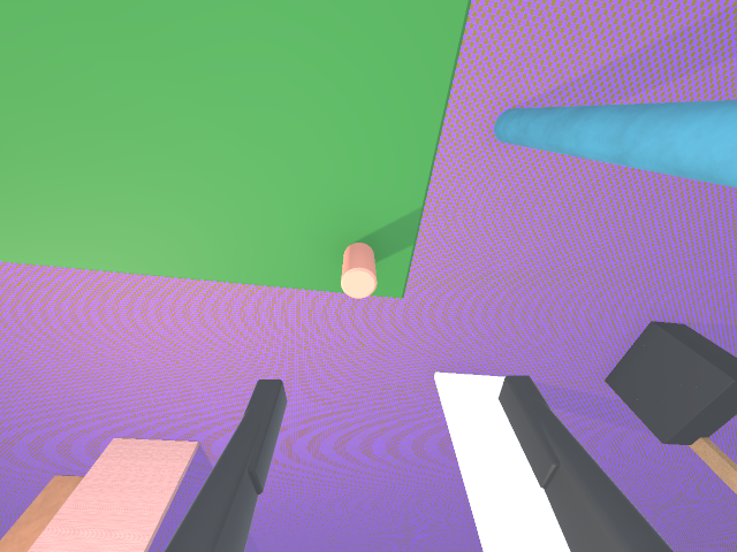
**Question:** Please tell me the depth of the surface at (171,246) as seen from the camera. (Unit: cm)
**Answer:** Approx. 17.8 cm

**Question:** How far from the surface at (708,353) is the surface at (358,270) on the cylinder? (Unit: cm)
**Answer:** Approx. 161.5 cm

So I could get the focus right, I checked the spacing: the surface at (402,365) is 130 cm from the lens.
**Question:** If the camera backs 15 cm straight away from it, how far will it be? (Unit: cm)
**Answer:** 145 cm

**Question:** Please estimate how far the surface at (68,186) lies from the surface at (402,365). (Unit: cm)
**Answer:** Approx. 127.5 cm

